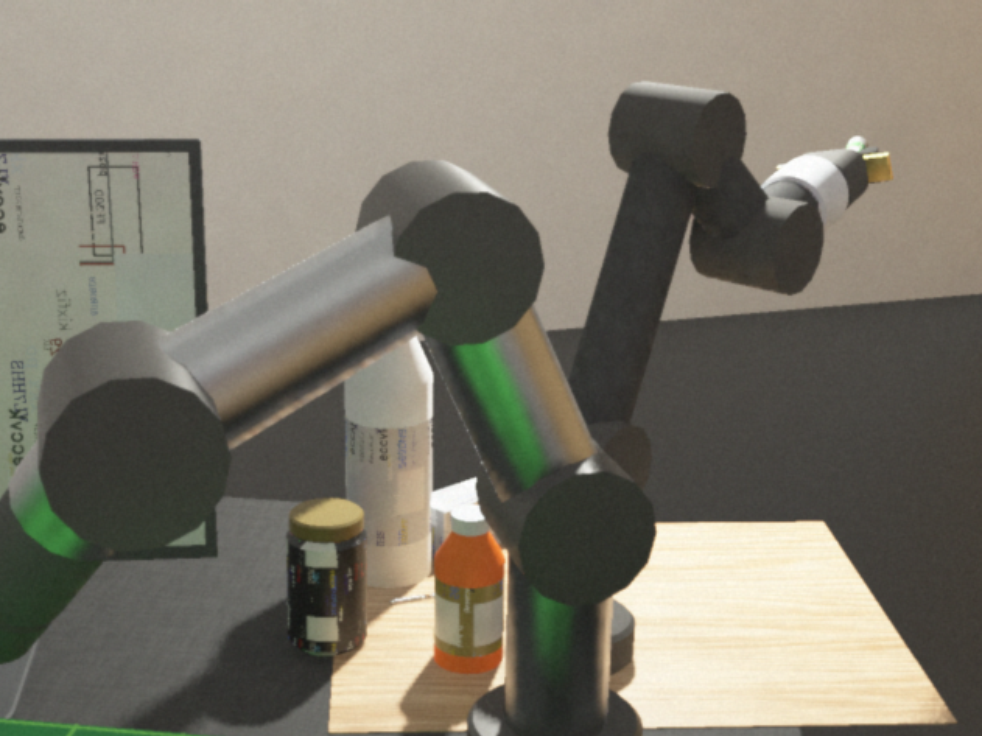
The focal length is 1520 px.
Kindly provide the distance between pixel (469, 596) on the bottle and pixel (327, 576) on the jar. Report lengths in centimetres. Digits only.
11.3

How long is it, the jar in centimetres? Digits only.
12.5

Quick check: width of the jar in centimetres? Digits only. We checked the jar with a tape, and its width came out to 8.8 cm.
8.8

